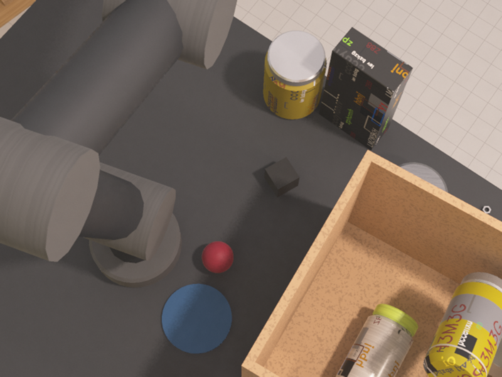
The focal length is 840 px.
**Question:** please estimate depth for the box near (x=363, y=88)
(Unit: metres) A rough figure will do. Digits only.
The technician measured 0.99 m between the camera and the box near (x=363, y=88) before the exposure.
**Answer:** 0.99

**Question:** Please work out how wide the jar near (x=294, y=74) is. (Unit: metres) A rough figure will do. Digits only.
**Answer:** 0.08

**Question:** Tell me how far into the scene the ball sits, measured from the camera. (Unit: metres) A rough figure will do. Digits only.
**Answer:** 1.03

